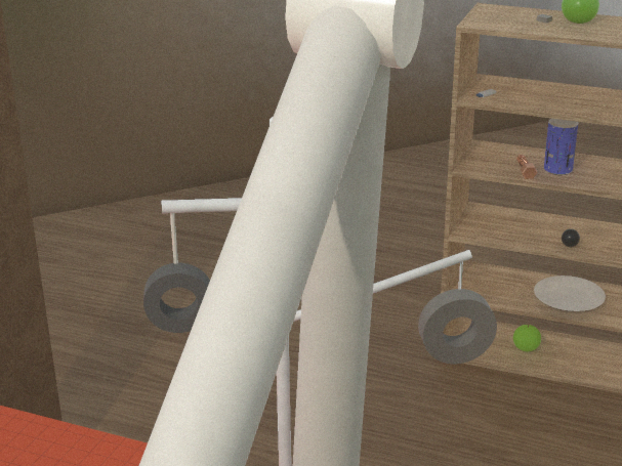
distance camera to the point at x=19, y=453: 49 inches
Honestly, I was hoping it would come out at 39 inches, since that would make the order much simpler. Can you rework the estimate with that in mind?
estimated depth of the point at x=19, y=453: 49 inches
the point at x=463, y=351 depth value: 38 inches
